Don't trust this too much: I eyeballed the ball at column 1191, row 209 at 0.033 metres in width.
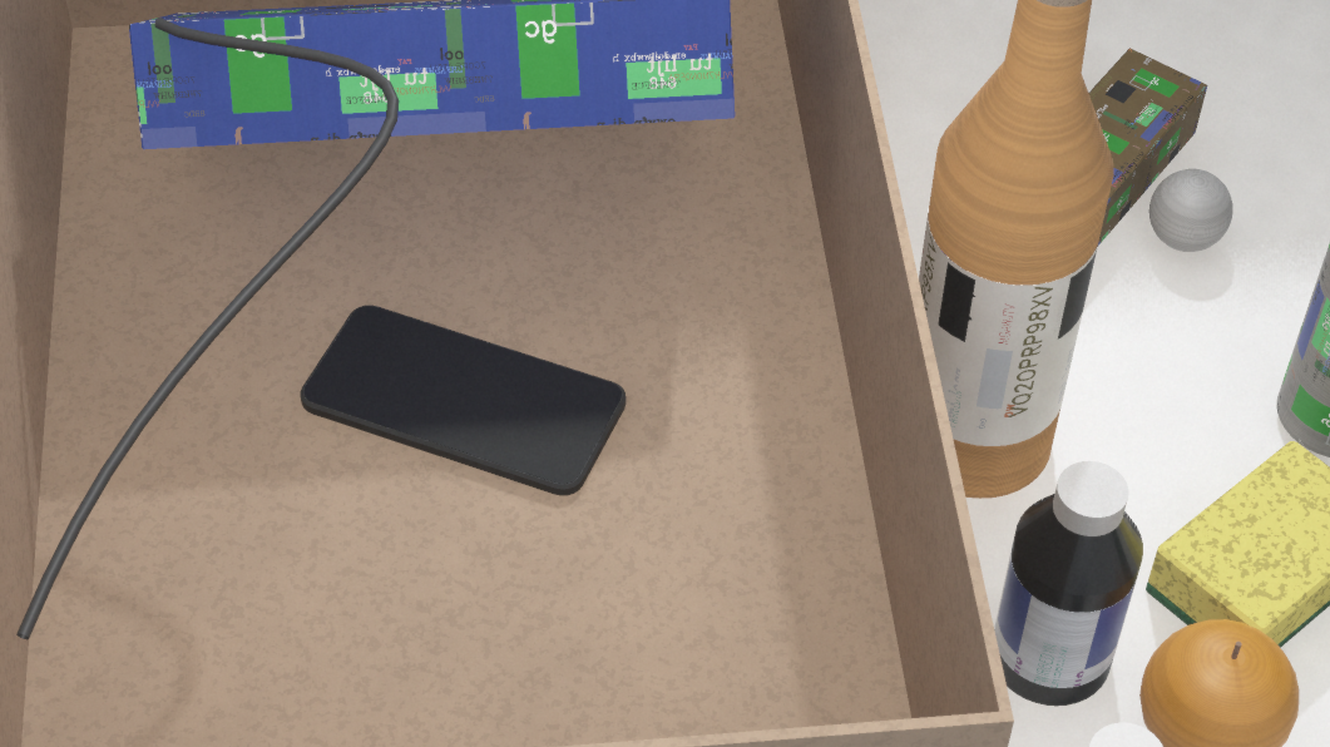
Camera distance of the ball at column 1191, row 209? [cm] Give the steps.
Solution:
Real size ≈ 4.1 cm
Endpoints: (1150, 210), (1231, 210)
Size in pixels = 1231 - 1150 = 81 px
Focal length ≈ 2380 px
Depth = focal length × real size / size in pixels = 2380 × 4.1 / 81 = 120.5 cm
